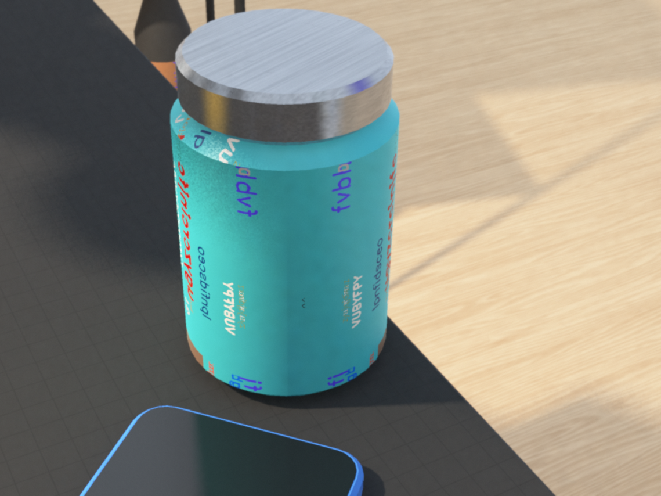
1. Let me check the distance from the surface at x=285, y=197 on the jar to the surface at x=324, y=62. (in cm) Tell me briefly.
Estimated: 3.8 cm.
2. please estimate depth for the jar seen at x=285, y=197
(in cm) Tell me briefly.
About 27.6 cm.
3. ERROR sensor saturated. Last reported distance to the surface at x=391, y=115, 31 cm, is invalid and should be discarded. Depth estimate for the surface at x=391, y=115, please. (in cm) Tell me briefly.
29.3 cm or so.
